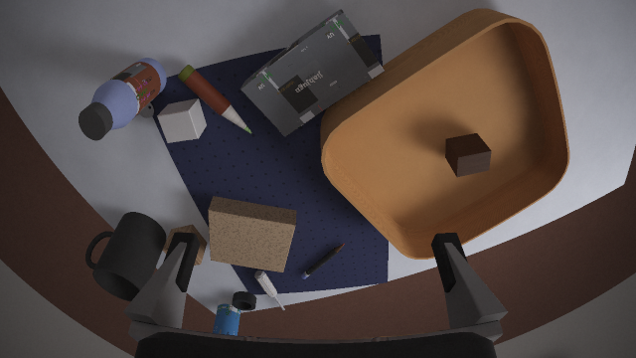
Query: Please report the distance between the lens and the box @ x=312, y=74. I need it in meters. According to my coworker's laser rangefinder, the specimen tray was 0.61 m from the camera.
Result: 0.265 m
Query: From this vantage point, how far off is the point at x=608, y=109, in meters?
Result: 0.298 m
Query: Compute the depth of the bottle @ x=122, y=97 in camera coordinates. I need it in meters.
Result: 0.213 m
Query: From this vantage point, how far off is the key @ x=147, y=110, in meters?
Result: 0.305 m
